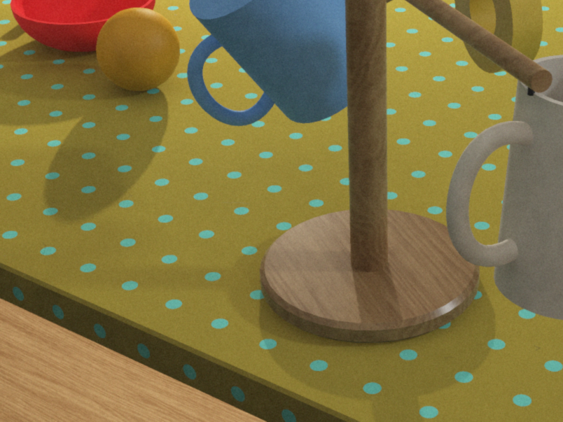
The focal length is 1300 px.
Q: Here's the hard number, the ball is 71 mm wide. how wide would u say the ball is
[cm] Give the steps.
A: True size ≈ 7.1 cm (as stated)
There's nothing to calculate: the width is 7.1 cm.
